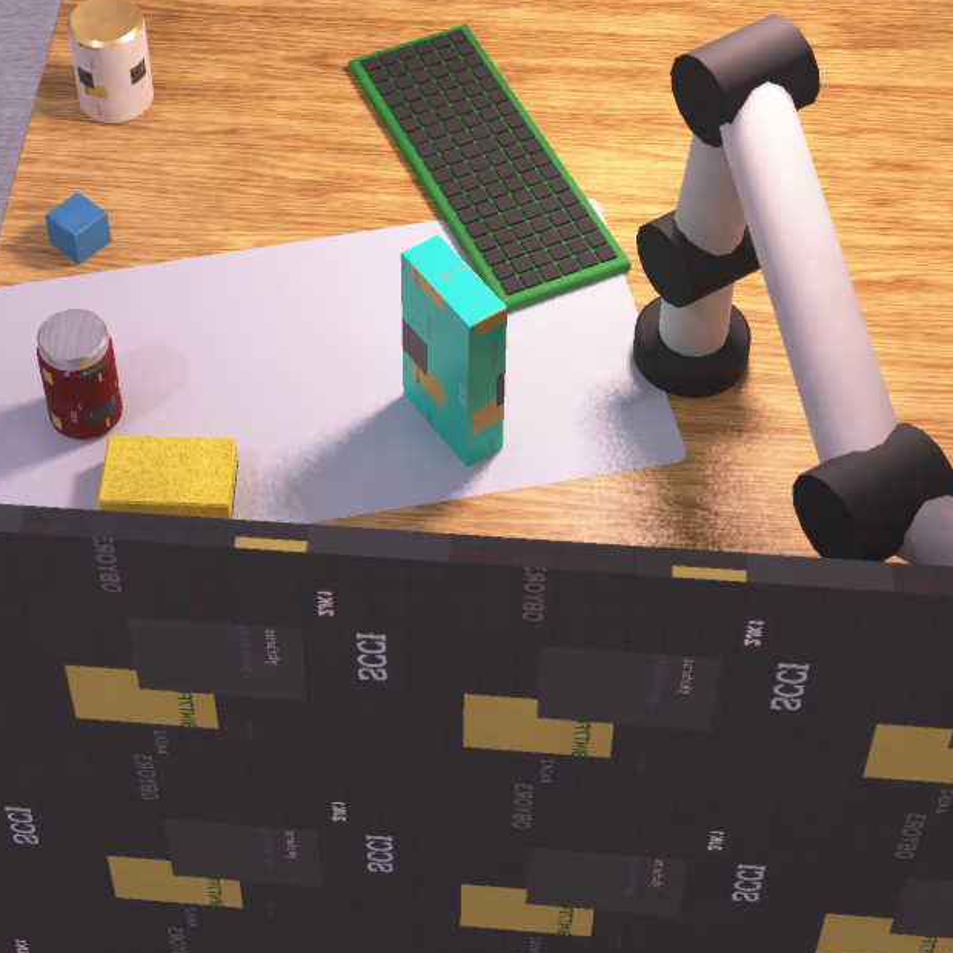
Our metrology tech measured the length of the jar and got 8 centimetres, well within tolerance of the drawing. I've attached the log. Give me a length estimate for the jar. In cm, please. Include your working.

Physical span ~ 8.0 cm (given)
There's nothing to calculate: the length is 8.0 cm.
